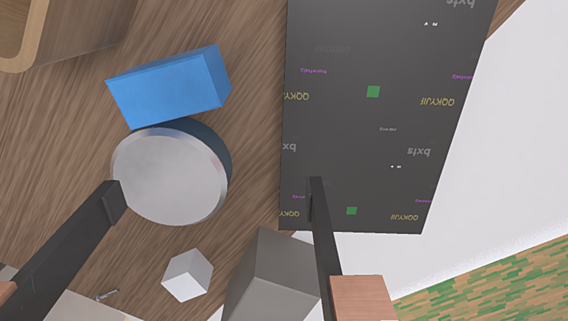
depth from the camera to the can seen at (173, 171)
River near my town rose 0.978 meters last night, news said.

0.218 meters.

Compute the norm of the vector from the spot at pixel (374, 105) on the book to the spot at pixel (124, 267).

0.286 meters.

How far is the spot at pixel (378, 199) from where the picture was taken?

0.236 meters.

